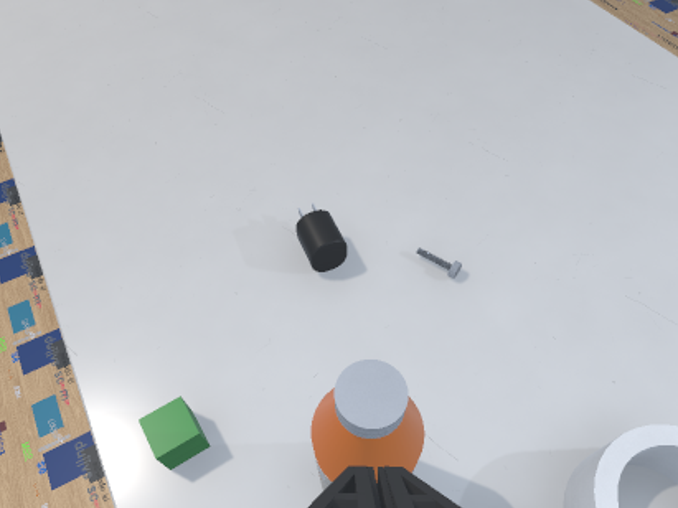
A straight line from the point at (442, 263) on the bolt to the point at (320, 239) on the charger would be 105 mm long.
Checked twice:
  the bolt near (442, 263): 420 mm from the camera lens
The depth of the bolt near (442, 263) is 420 mm.
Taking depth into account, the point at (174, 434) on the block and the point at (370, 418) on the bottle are 181 mm apart.
